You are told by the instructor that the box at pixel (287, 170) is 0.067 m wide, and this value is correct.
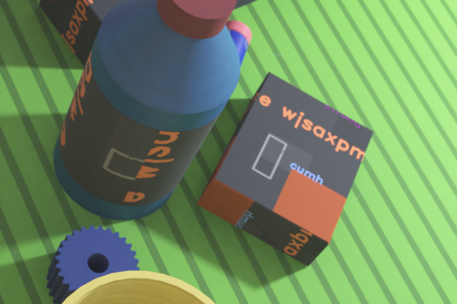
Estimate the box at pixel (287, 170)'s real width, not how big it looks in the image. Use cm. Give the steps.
Real span ~ 6.7 cm (as stated)
No estimate is needed, so the answer is 6.7 cm.
